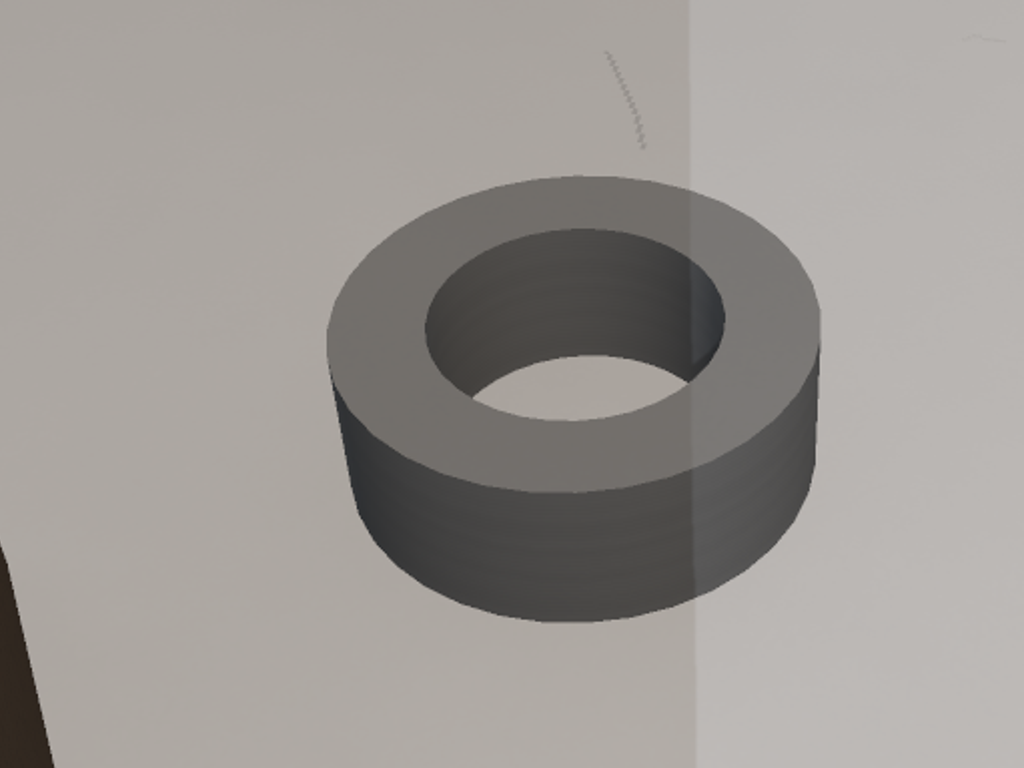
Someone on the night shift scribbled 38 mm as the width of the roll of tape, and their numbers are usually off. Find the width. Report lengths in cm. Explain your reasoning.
Depth: about 19.5 cm
Edges: (335, 400), (816, 400)
Apparent size = 816 - 335 = 481 px
Focal length: about 1890 px
True size = depth * apparent size / focal length = 19.5 * 481 / 1890 = 5.0 cm
